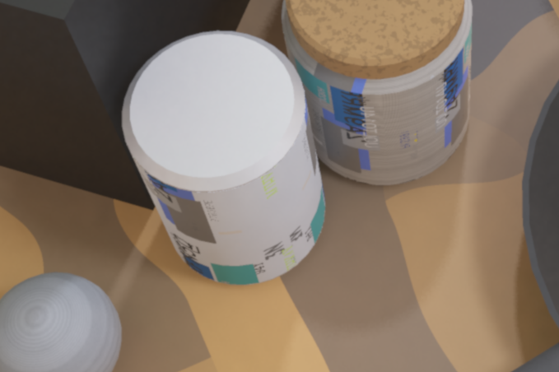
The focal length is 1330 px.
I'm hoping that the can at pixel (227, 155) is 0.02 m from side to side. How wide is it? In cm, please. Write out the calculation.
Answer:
Distance ≈ 54.0 cm
Endpoints: (150, 194), (309, 121)
Apparent size = √((309 − 150)² + (194 − 121)²) = 175 px
Physical size = distance × apparent size / focal length = 54.0 × 175 / 1330 = 7.1 cm
